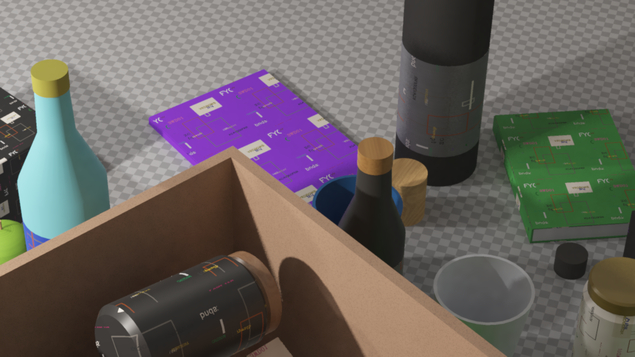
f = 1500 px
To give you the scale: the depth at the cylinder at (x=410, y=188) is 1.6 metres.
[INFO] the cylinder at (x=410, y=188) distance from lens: 1.6 metres.
